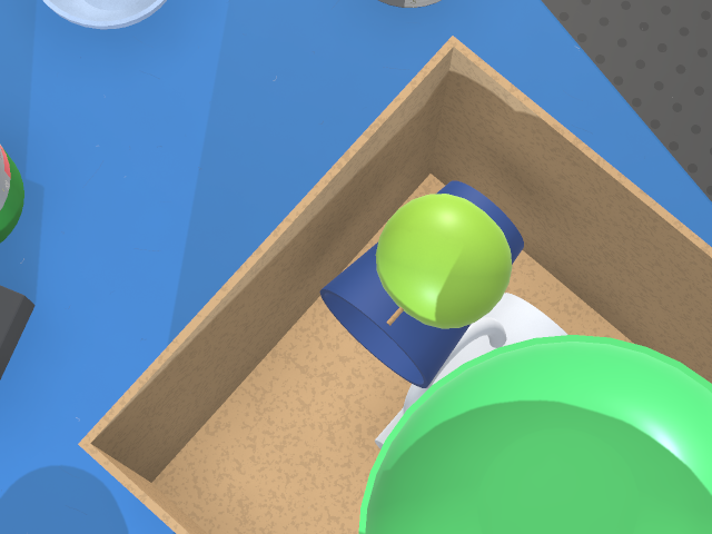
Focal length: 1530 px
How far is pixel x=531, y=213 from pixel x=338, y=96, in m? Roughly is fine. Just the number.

0.17

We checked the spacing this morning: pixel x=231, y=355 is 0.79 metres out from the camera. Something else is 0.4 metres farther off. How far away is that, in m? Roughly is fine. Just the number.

1.19

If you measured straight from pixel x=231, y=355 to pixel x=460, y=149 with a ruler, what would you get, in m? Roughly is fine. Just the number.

0.16

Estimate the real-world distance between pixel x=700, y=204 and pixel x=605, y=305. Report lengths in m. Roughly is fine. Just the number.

0.1

